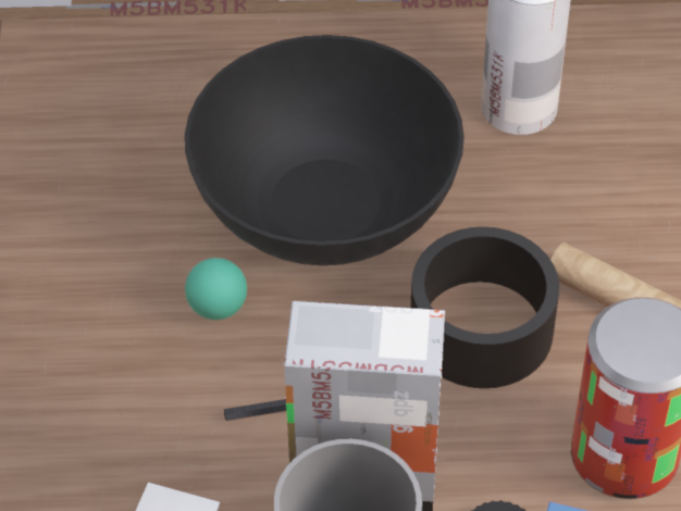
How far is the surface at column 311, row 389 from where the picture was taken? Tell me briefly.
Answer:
105.8 centimeters from the camera.
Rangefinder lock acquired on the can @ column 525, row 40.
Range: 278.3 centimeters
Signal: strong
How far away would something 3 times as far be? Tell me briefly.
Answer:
Going by the figure you gave, it's 834.9 centimeters.
